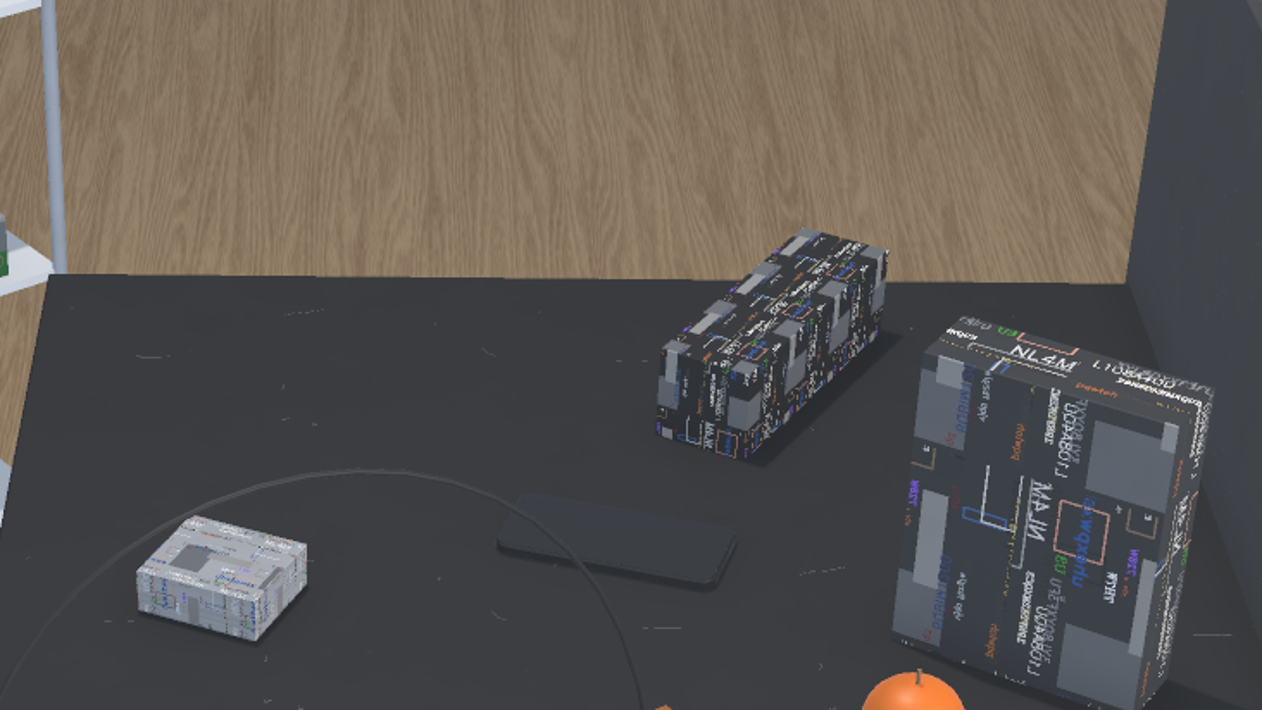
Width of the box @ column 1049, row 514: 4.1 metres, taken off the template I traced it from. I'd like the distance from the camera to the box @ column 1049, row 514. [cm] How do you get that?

4.1 metres can't be right, so I'll go by the picture.
Physical size ≈ 17.0 cm
Edges: (908, 494), (1189, 541)
Size in the image = √((1189 - 908)² + (541 - 494)²) = 285 px
Focal length ≈ 3430 px
Distance = focal length × physical size / size in the image = 3430 × 17.0 / 285 = 204.6 cm
